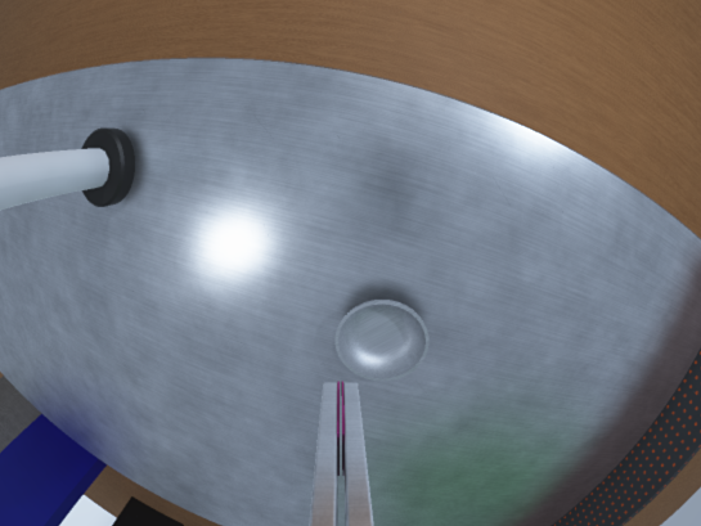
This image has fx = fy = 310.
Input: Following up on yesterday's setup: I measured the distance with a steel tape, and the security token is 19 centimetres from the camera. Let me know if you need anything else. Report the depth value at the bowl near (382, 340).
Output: 28.9 centimetres.
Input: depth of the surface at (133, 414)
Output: 39.7 centimetres.
